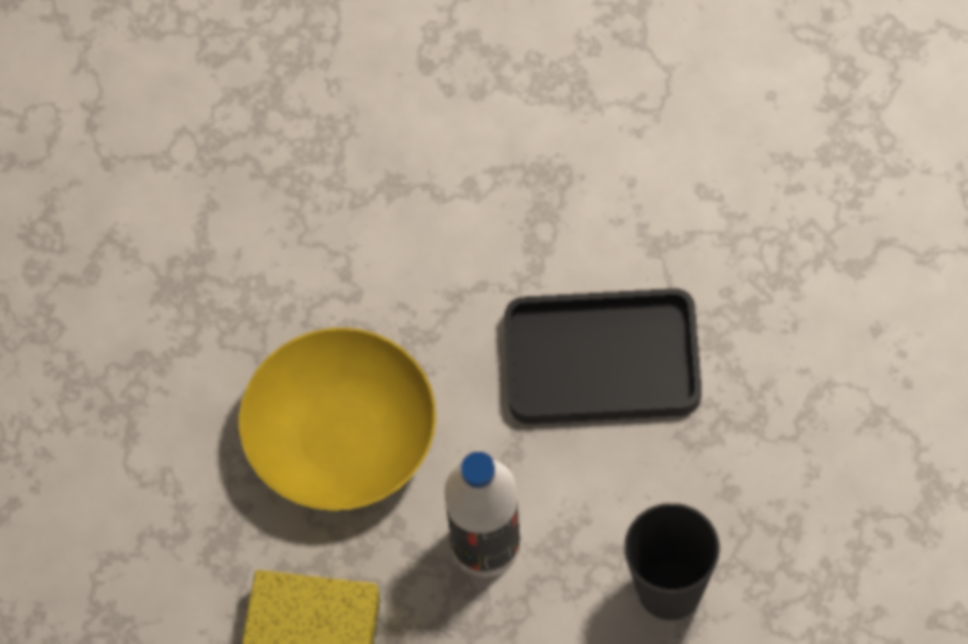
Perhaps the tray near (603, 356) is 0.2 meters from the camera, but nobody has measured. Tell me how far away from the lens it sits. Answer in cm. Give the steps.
True size ≈ 18.1 cm
Opposite edges: (506, 361), (696, 350)
Size in the image = √((696 − 506)² + (361 − 350)²) = 190 px
Focal length ≈ 3290 px
Distance from the camera = focal length × true size / size in the image = 3290 × 18.1 / 190 = 313.4 cm
